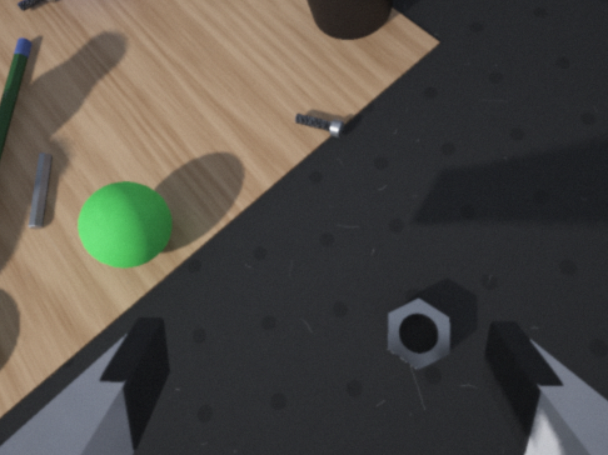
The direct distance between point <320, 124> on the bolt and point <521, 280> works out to 4.9 inches.
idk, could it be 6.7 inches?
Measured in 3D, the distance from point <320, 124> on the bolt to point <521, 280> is 4.9 inches.
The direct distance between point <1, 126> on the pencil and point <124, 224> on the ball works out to 5.6 inches.
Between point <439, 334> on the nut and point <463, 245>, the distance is 1.9 inches.
